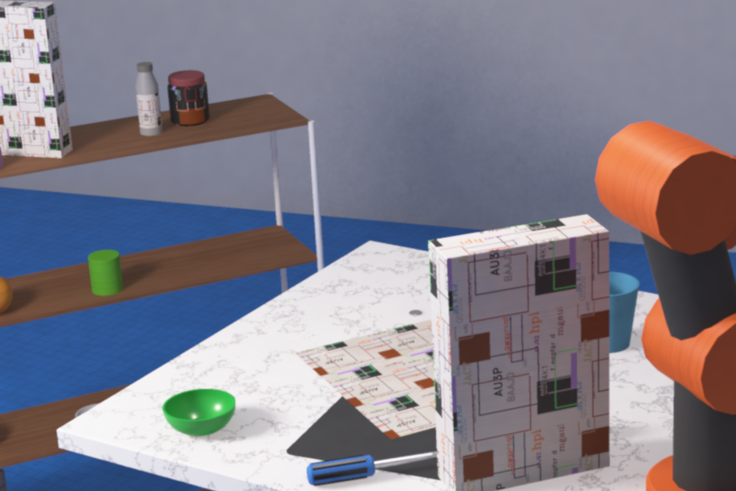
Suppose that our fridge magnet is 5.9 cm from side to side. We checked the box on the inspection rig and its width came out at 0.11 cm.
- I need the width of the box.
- About 20 cm, going by the photo. Is 0.11 cm a typo?
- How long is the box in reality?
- I'd say 30 cm.
